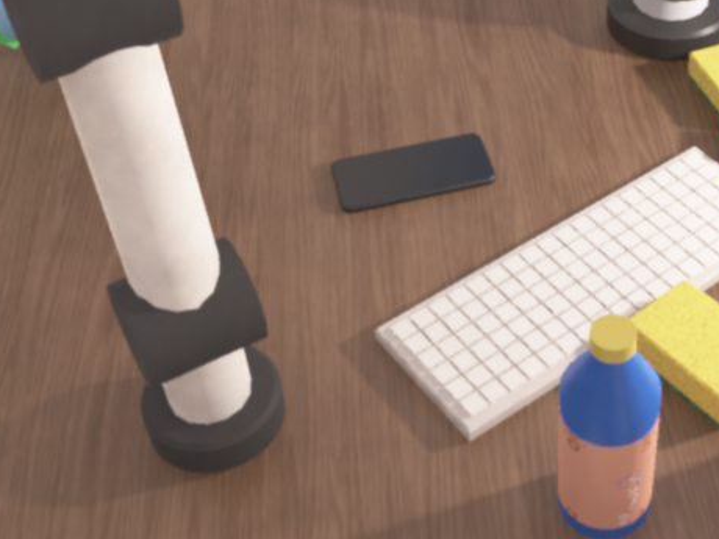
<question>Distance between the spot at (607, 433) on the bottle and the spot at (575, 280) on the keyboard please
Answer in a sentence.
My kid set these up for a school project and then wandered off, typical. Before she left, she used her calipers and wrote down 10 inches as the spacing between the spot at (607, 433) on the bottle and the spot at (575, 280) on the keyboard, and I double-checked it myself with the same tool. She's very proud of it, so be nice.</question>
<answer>It's 10 inches.</answer>
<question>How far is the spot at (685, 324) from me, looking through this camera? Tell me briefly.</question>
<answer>38 inches from the camera.</answer>
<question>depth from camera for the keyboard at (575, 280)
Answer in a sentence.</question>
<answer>It's 40.8 inches away.</answer>
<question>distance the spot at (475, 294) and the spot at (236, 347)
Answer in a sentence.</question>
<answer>I get 8.8 inches.</answer>
